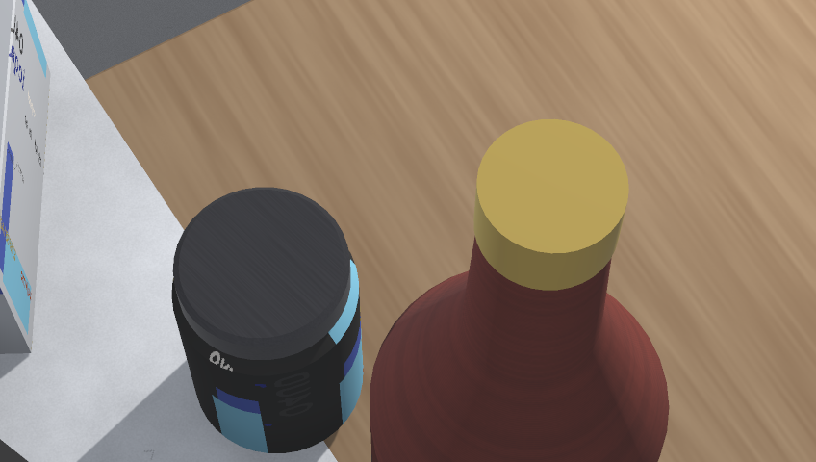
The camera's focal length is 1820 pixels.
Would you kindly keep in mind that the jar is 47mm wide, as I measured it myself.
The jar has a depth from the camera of 450mm.
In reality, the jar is 47mm wide.
